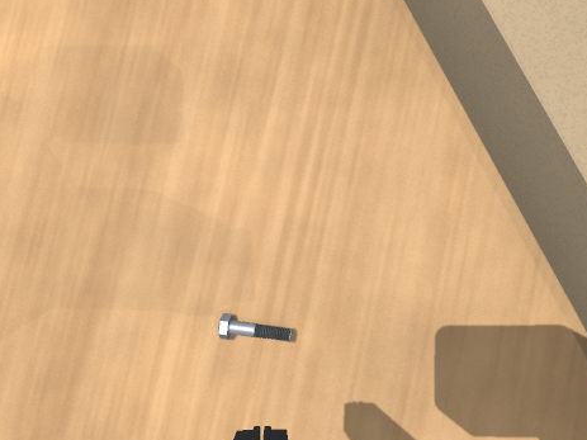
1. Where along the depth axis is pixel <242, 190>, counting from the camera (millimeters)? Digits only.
186
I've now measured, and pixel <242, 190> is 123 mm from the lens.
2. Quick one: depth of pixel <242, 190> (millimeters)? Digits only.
123
